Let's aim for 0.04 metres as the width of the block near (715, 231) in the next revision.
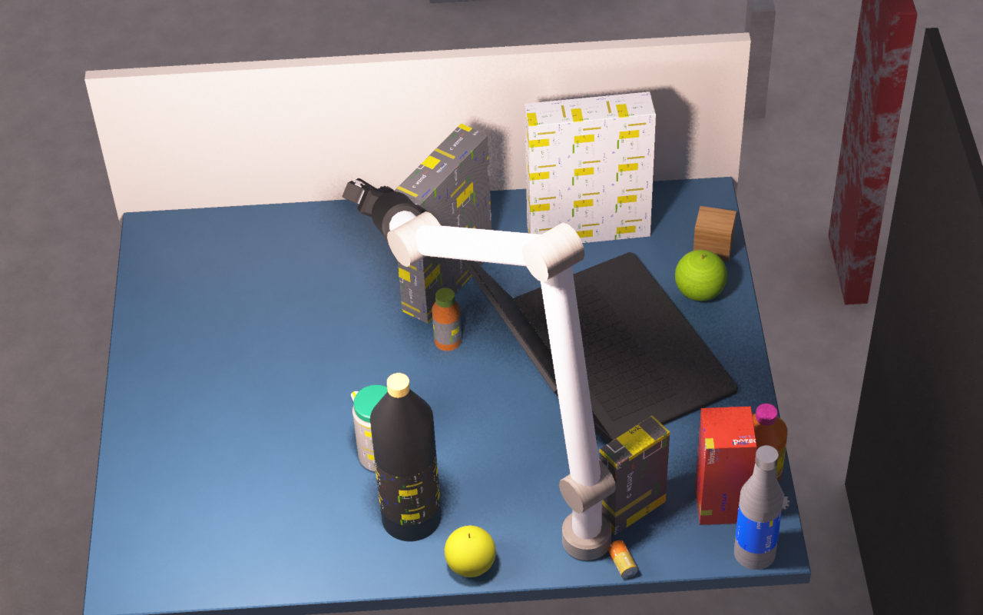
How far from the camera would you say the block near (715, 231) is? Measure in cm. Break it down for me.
Real size ≈ 6.3 cm
Endpoints: (695, 230), (734, 236)
Size in the image = √((734 - 695)² + (236 - 230)²) = 39 px
Focal length ≈ 1940 px
Depth = focal length · real size / size in the image = 1940 · 6.3 / 39 = 313.4 cm
